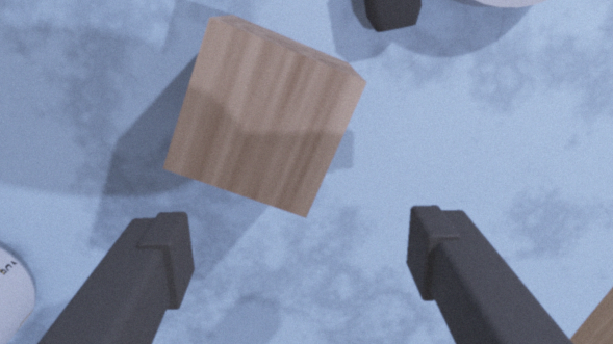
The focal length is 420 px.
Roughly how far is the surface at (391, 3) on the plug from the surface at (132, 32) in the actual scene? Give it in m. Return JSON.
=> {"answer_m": 0.096}
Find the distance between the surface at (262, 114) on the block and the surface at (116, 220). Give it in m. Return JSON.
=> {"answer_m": 0.102}
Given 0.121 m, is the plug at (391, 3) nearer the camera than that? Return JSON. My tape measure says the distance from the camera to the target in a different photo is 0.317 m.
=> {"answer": false}
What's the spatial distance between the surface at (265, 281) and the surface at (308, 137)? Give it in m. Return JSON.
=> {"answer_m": 0.098}
